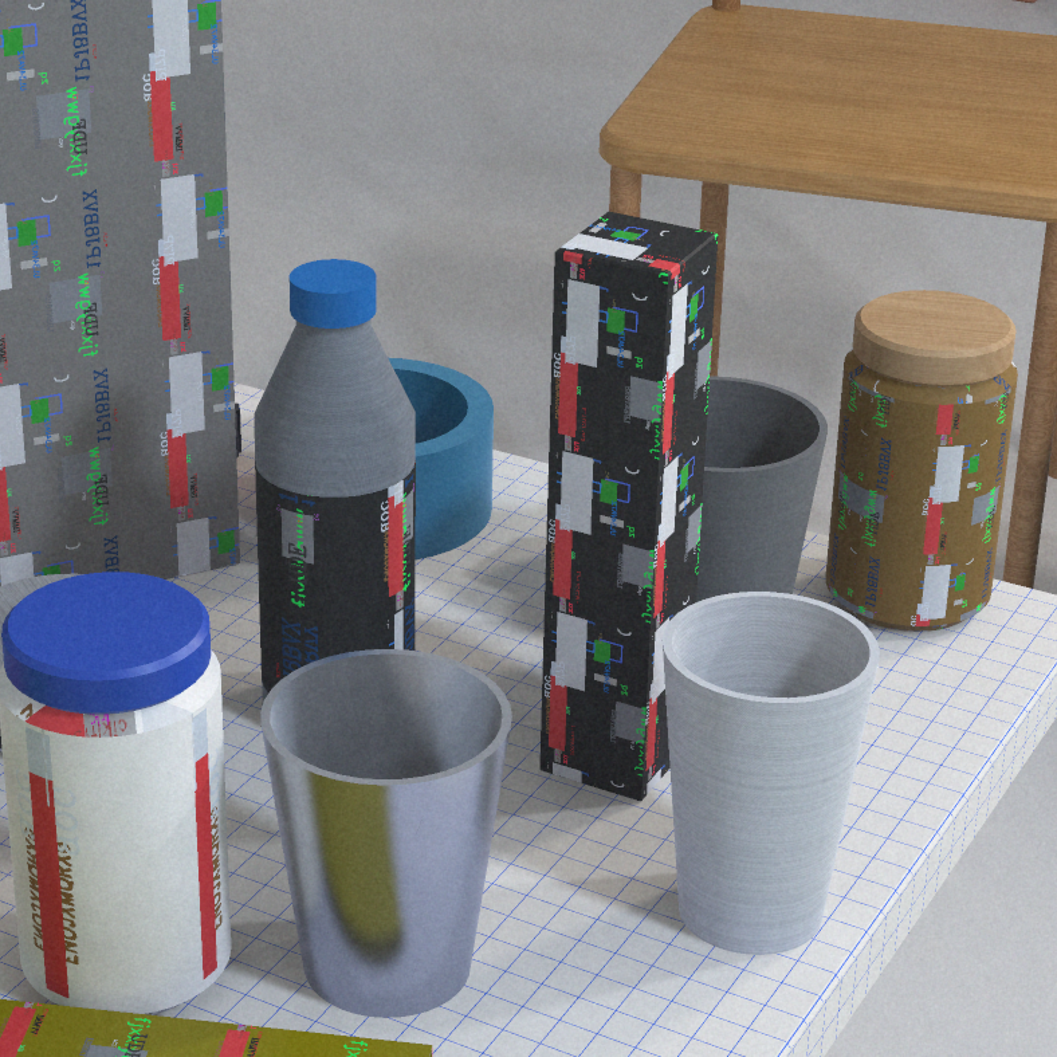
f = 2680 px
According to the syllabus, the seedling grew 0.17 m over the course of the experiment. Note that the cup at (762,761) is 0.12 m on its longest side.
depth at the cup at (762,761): 0.85 m
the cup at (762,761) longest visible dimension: 0.12 m
